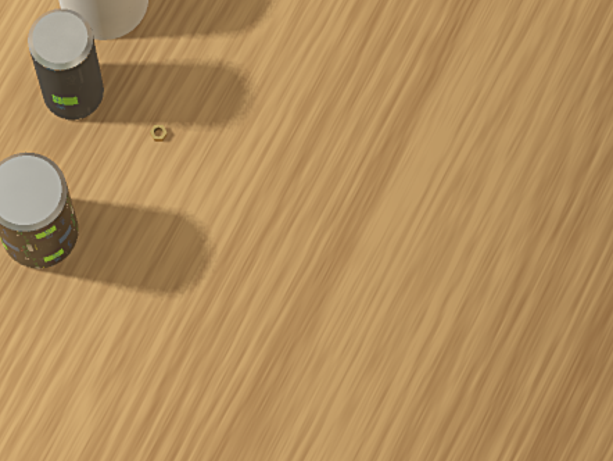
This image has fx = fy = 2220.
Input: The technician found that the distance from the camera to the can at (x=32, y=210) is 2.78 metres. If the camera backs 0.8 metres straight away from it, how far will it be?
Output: 3.58 metres.
